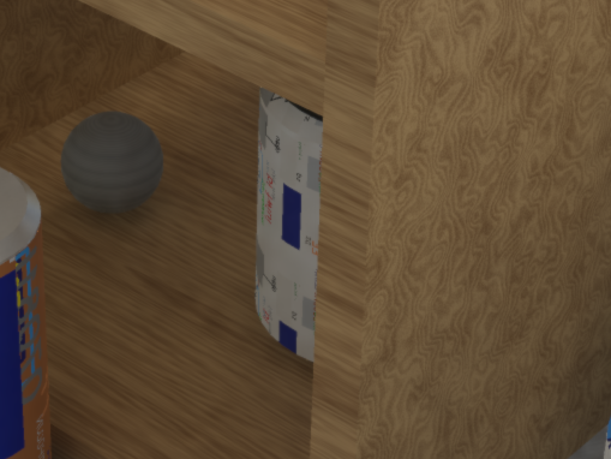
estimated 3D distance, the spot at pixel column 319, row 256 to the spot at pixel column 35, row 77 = 30.3 cm
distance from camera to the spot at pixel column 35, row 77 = 92.5 cm
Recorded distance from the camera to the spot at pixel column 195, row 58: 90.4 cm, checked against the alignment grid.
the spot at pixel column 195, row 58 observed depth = 90.4 cm
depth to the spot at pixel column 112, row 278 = 78.1 cm
